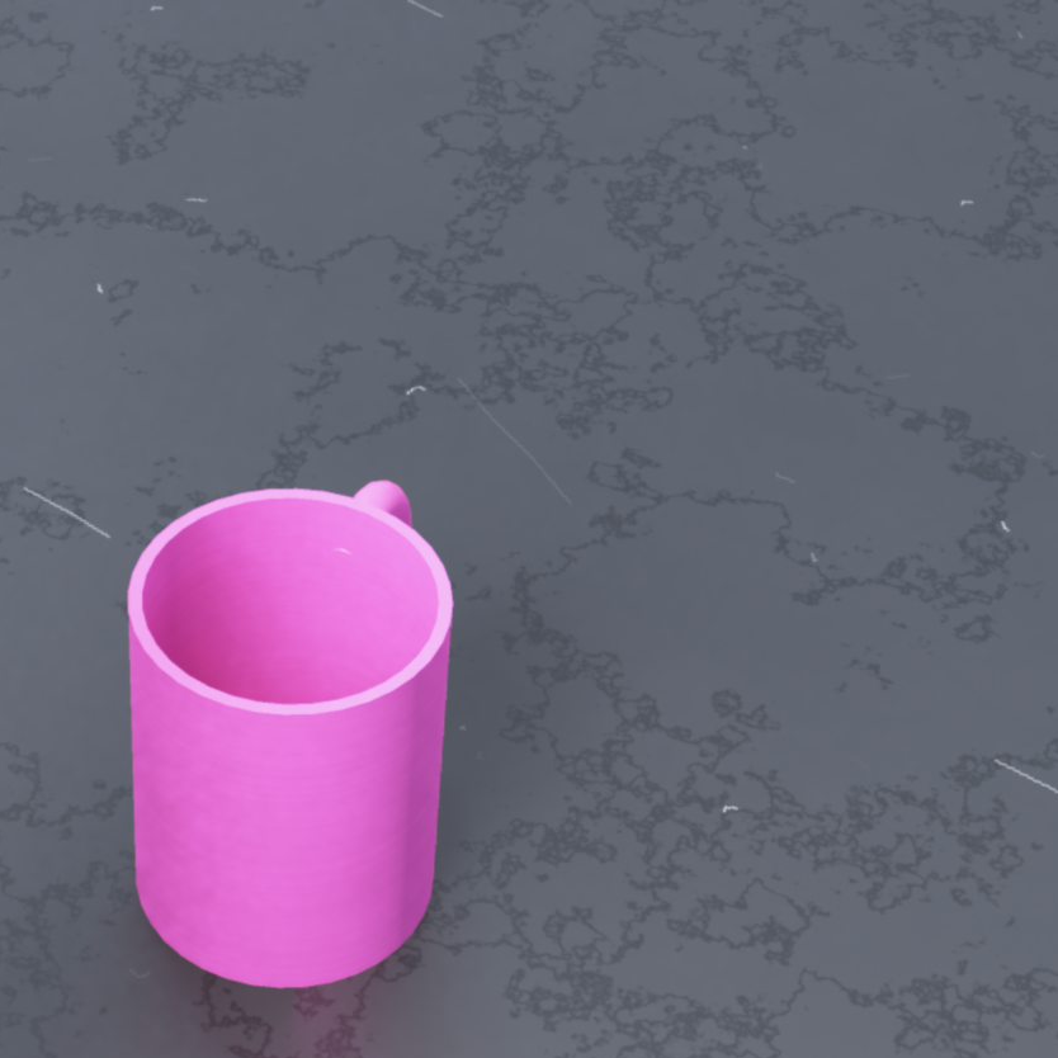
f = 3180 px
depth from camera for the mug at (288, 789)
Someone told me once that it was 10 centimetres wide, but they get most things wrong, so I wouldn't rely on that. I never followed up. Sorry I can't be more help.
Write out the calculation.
Actual size ≈ 7.1 cm
Edges: (132, 739), (443, 731)
Apparent size = √((443 − 132)² + (739 − 731)²) = 311 px
Depth = focal length × actual size ÷ apparent size = 3180 × 7.1 ÷ 311 = 72.6 cm
